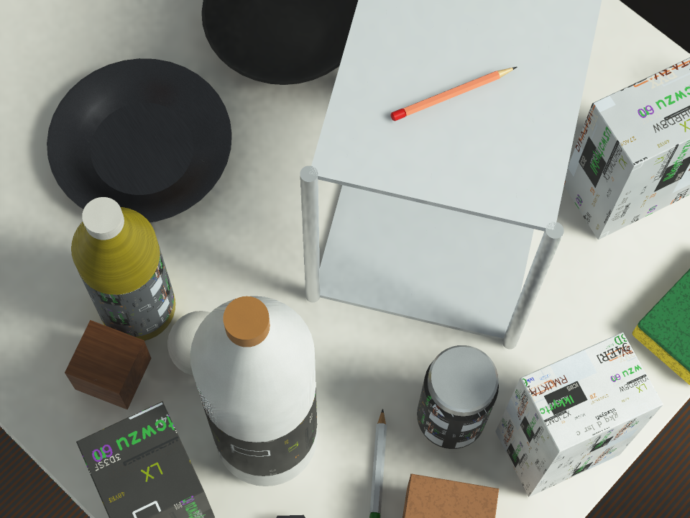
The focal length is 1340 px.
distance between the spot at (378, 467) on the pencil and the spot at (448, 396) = 13 cm
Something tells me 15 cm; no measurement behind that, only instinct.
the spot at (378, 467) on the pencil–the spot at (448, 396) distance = 13 cm
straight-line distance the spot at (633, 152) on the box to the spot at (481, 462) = 29 cm
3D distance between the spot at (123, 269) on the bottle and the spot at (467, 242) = 34 cm
